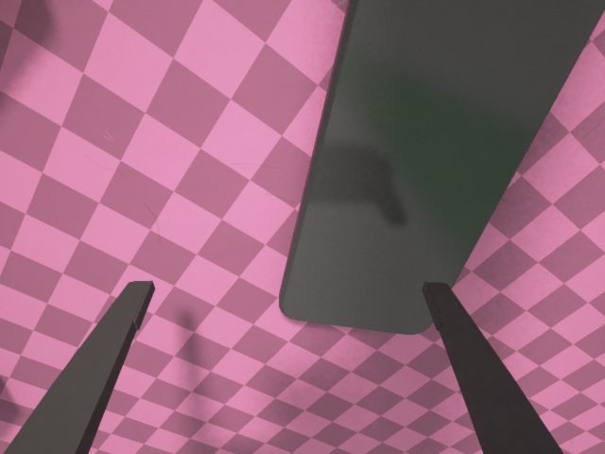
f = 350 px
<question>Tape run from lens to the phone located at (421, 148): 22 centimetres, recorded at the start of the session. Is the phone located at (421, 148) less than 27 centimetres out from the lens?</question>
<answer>yes</answer>
